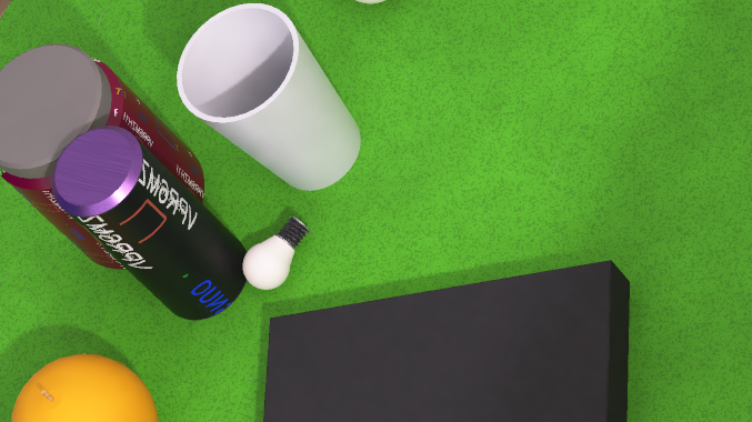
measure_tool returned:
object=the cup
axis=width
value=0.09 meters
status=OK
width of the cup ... 0.09 meters
